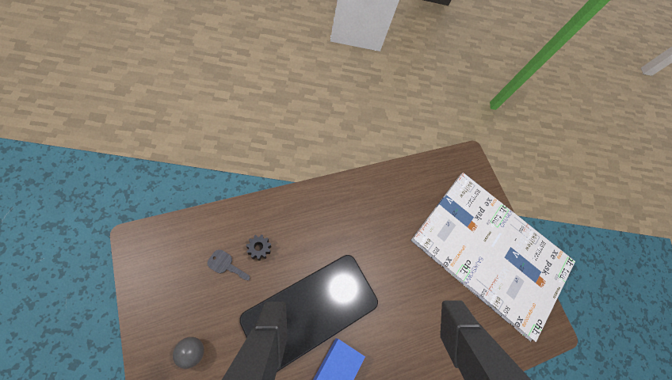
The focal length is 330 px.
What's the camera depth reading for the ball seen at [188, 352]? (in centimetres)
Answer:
approx. 34.4 centimeters
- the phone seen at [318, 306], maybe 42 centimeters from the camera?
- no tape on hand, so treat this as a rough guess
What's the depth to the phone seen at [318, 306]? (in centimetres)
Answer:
approx. 40.2 centimeters
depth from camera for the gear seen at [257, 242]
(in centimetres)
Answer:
approx. 41.2 centimeters
